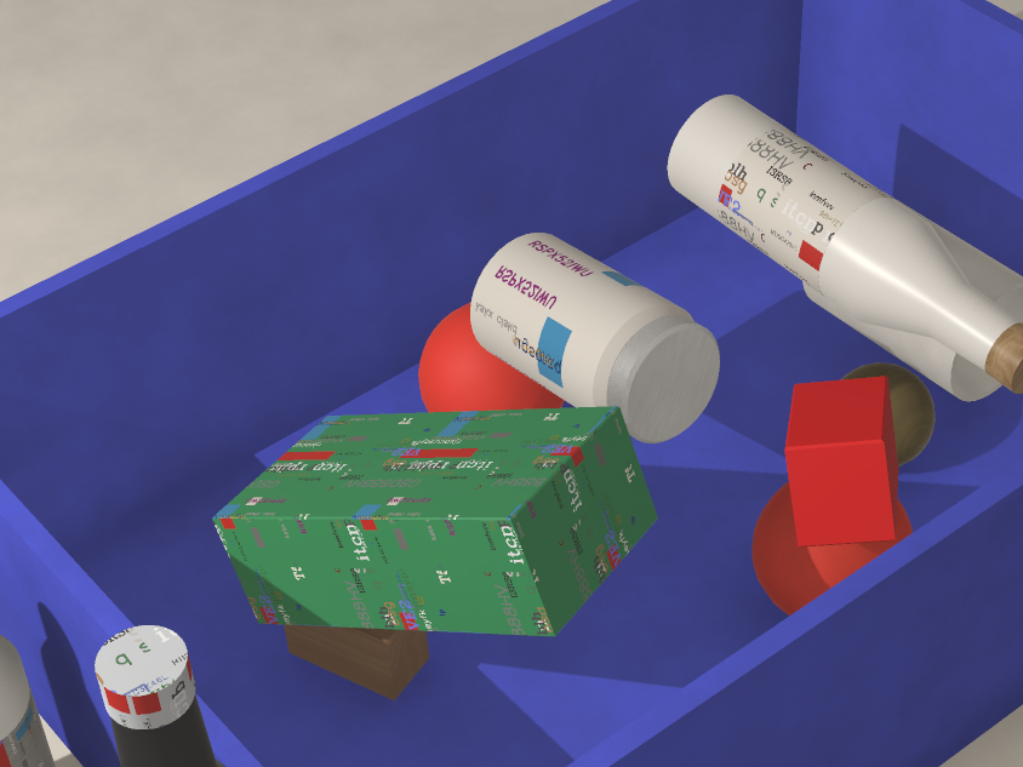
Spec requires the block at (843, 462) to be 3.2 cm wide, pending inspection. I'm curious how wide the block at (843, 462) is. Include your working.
Depth ≈ 97.7 cm
Endpoints: (787, 467), (896, 457)
Apparent size = √((896 − 787)² + (467 − 457)²) = 109 px
Focal length ≈ 2180 px
Real size = depth × apparent size ÷ focal length = 97.7 × 109 ÷ 2180 = 4.9 cm
